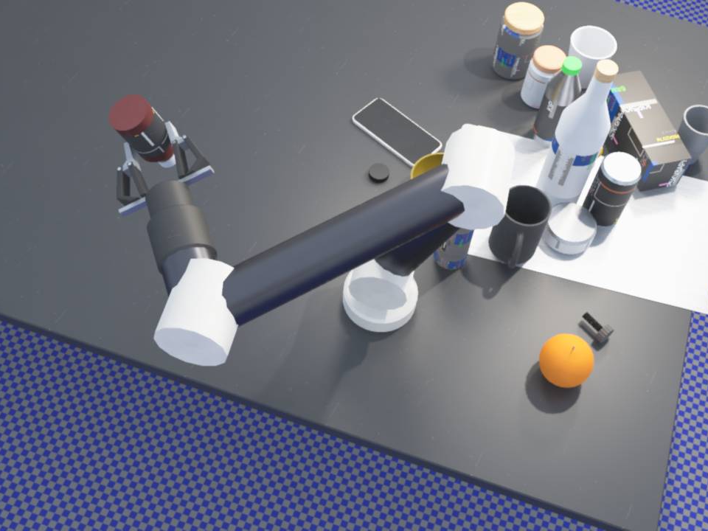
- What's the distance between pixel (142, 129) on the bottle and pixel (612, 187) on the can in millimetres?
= 725
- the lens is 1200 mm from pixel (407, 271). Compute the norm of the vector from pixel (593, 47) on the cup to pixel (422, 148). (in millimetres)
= 379
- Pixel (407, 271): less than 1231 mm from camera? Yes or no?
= Yes.
